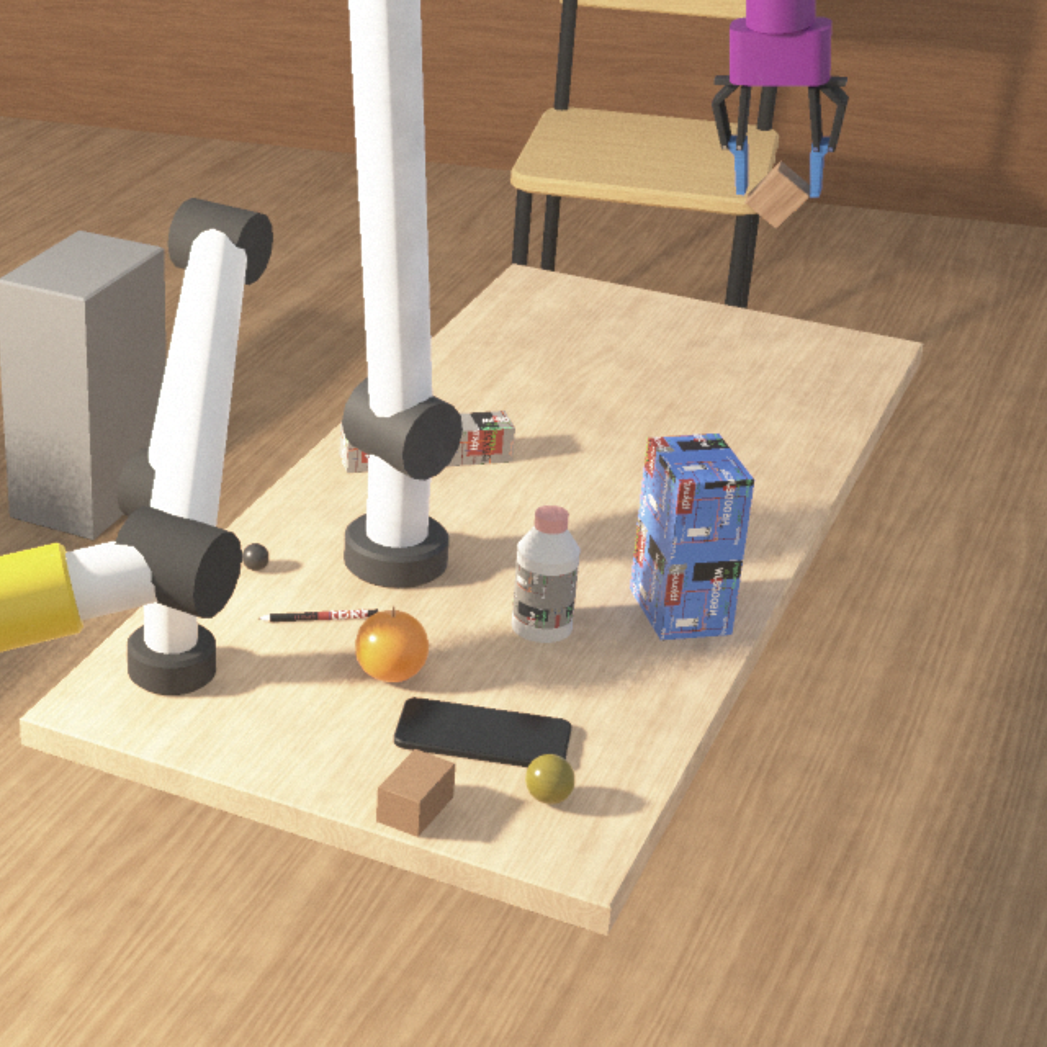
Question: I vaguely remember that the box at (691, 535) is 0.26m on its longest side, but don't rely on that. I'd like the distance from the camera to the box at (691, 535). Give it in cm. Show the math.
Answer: Physical span ≈ 18.7 cm
Endpoints: (680, 639), (703, 434)
Span in pixels = sqrt((703 - 680)^2 + (639 - 434)^2) = 206 px
Focal length ≈ 2010 px
Distance = focal length * physical span / span in pixels = 2010 * 18.7 / 206 = 182.5 cm
